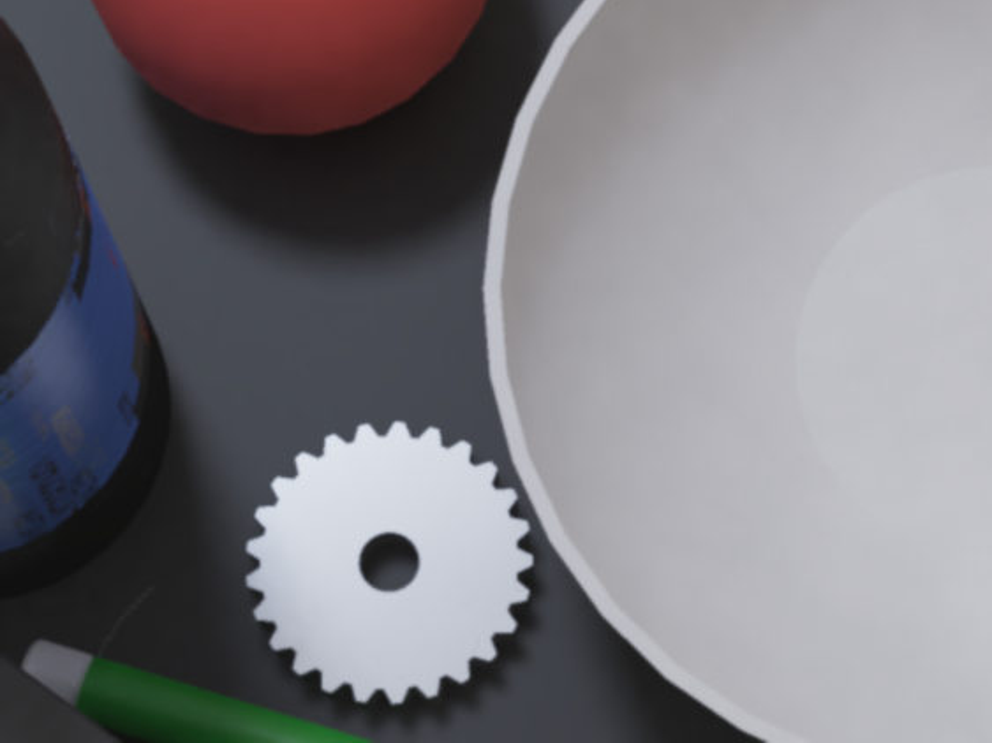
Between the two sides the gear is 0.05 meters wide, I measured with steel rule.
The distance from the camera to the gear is 1.2 meters.
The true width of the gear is 0.05 meters.
